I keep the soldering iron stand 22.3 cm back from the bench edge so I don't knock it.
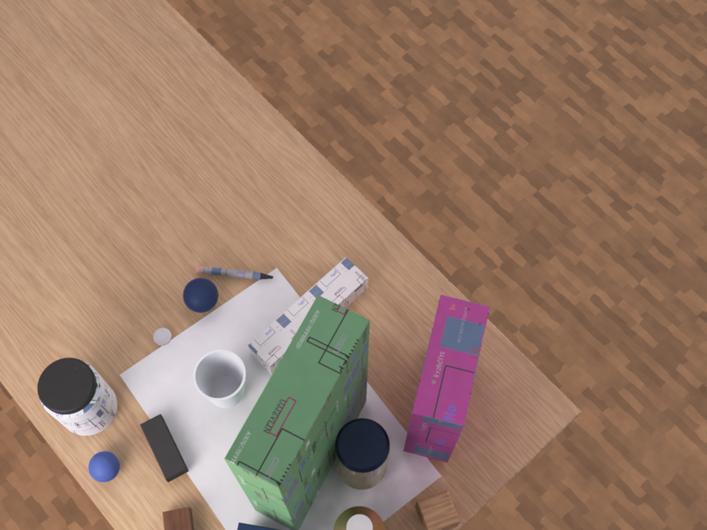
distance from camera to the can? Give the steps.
True span ≈ 6.3 cm
Edges: (336, 454), (388, 454)
Span in pixels = 388 - 336 = 52 px
Focal length ≈ 940 px
Depth = focal length · true span / span in pixels = 940 · 6.3 / 52 = 113.9 cm
